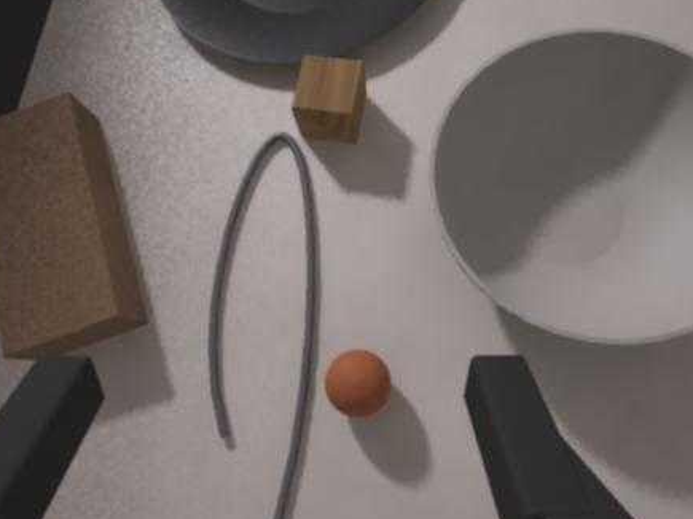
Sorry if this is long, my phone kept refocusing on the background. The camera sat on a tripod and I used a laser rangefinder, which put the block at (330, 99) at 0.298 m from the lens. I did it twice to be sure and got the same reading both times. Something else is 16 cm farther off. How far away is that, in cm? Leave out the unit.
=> 45.8
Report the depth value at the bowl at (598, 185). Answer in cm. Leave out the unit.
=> 30.6
